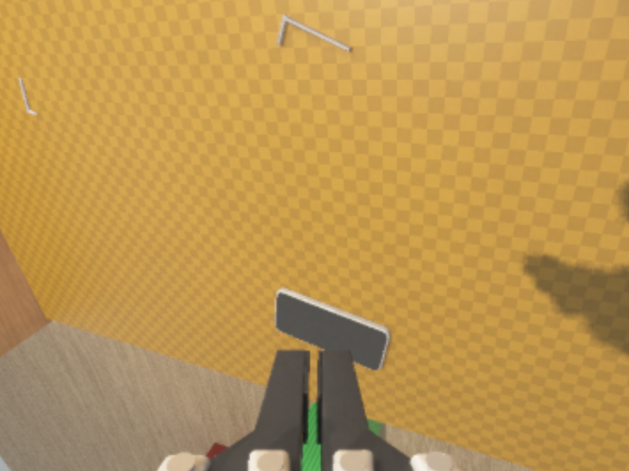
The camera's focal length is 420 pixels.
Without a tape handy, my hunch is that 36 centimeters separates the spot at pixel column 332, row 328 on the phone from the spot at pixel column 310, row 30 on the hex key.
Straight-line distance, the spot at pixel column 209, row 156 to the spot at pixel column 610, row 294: 41 centimeters.
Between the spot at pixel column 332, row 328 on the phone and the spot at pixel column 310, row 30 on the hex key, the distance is 32.3 centimeters.
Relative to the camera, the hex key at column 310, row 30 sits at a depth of 34.9 centimeters.
